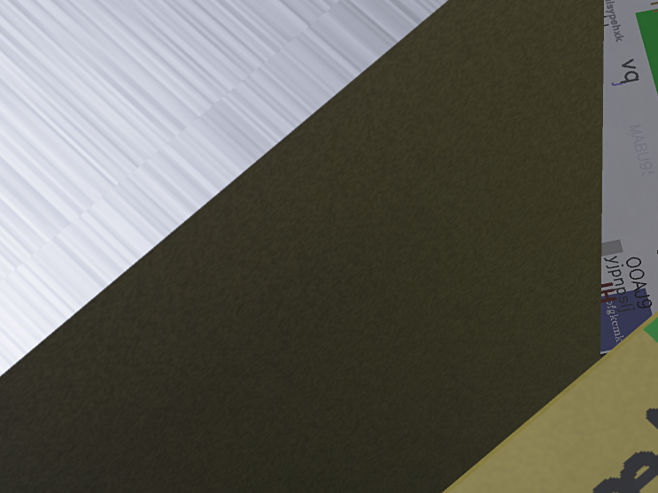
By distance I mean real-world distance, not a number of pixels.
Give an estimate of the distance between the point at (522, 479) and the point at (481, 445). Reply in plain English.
From the point at (522, 479) to the point at (481, 445) it is 12.5 centimeters.
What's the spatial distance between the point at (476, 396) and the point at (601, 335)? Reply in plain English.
The distance from the point at (476, 396) to the point at (601, 335) is 18.3 centimeters.
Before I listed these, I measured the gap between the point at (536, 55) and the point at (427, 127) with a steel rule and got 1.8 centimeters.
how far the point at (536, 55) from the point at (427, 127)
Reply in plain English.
The vector from the point at (536, 55) to the point at (427, 127) has a length of 1.8 centimeters.
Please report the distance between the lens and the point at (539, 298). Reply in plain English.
Relative to the camera, the point at (539, 298) sits at a depth of 42.5 centimeters.
